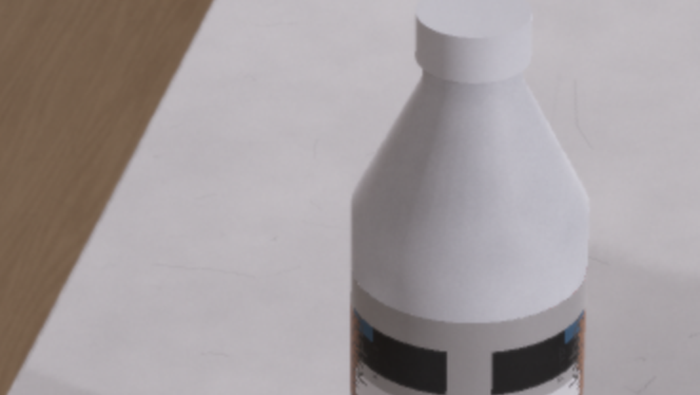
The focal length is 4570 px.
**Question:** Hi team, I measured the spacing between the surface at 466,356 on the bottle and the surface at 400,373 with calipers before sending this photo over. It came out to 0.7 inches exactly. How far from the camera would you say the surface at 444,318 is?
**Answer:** 41.2 inches.

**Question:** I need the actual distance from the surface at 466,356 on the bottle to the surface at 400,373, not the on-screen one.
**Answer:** 0.7 inches.

